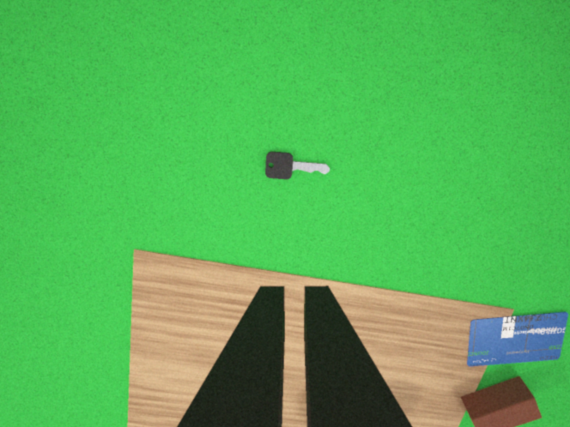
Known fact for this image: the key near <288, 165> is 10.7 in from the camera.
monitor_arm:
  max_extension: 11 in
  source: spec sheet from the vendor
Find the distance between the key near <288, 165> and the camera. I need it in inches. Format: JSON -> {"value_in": 10.7}
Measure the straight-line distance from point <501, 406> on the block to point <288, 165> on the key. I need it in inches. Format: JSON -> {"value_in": 10.5}
